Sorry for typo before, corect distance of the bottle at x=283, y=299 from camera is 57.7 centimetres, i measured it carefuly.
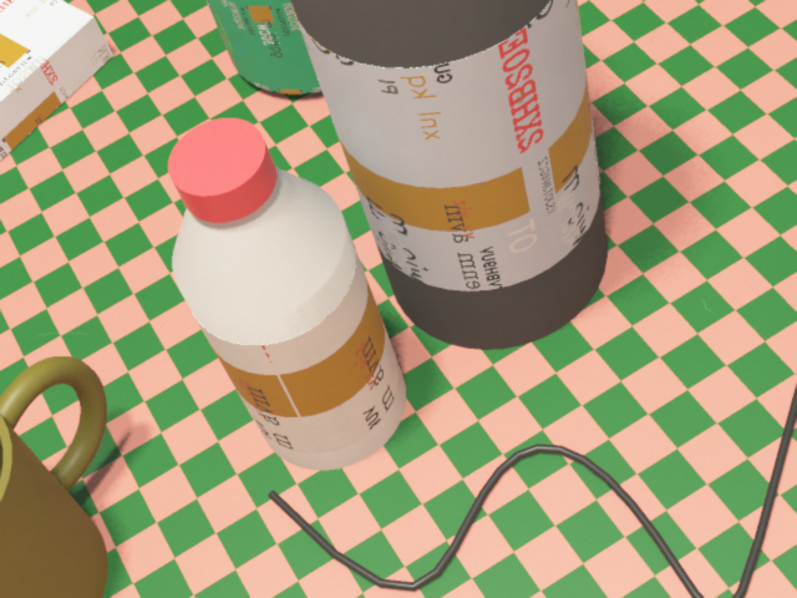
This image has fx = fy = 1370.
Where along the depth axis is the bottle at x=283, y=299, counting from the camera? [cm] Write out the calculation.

Distance from the camera ≈ 57.7 cm (your figure)
So the depth is 57.7 cm.
